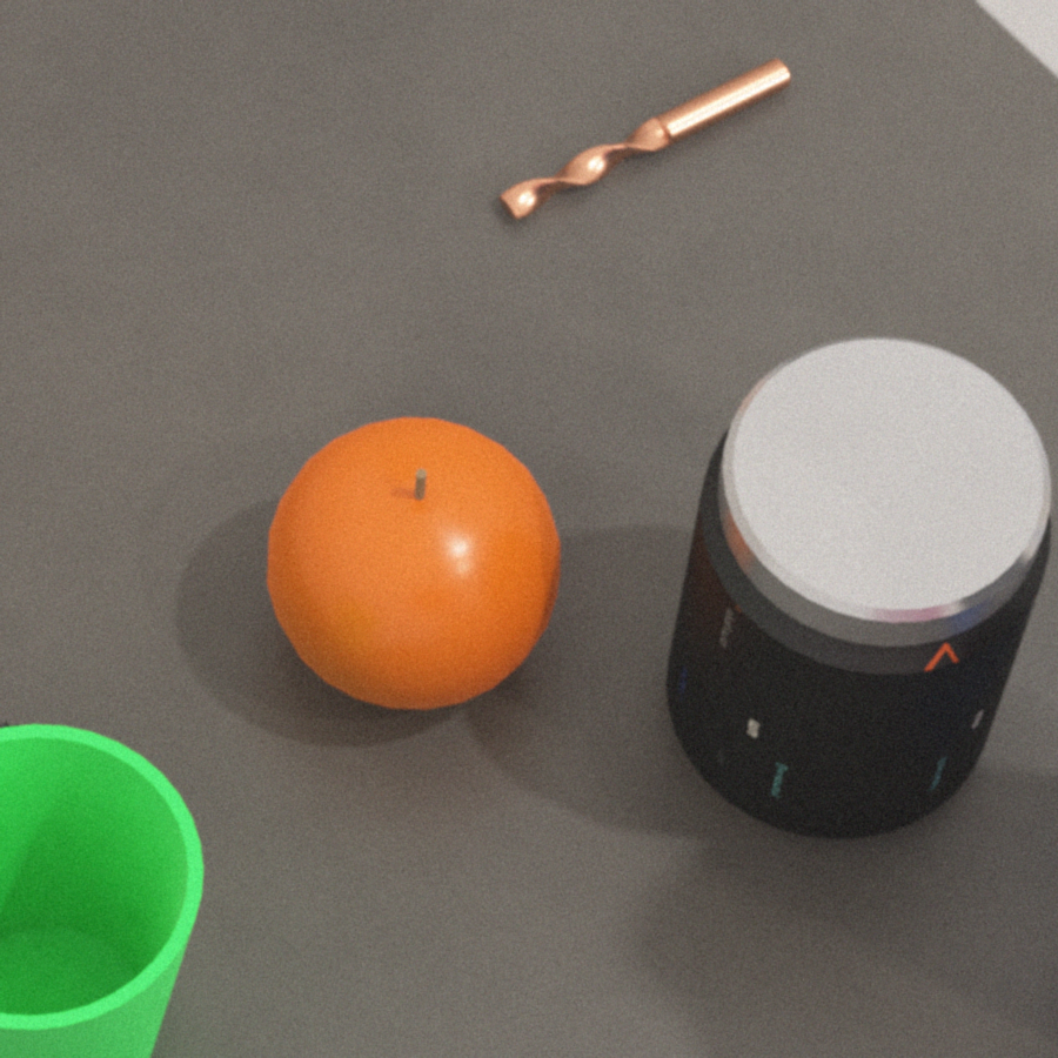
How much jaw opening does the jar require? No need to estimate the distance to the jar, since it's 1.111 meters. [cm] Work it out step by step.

Distance from the camera ≈ 111.1 cm (given)
Edge pixels: (691, 542), (1022, 633)
Apparent size = √((1022 - 691)² + (633 - 542)²) = 343 px
Focal length ≈ 4230 px
True size = distance from the camera · apparent size / focal length = 111.1 · 343 / 4230 = 9.0 cm
